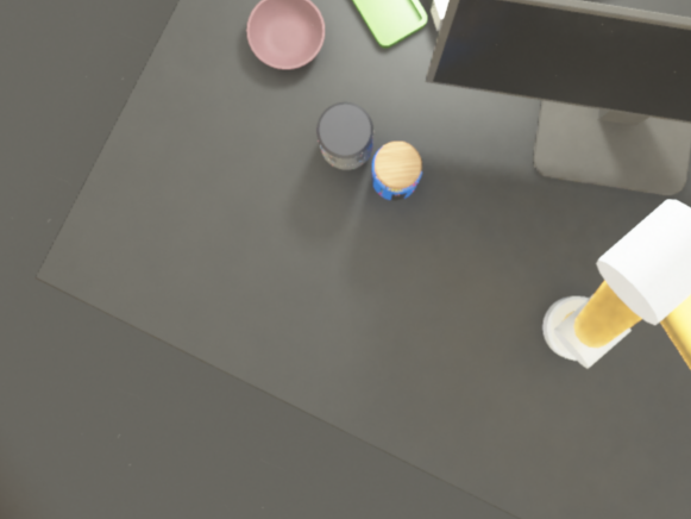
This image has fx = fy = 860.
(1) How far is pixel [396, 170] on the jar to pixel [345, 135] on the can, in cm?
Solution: About 8.3 cm apart.
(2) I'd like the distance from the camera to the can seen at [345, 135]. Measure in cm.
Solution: The can seen at [345, 135] sits about 110.8 cm away.
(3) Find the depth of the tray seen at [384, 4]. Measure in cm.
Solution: It's 122.1 cm away.
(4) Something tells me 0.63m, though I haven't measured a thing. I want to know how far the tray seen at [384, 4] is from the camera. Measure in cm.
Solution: That's 122.1 cm.
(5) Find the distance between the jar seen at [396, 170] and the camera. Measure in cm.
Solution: Depth: 108.8 cm.
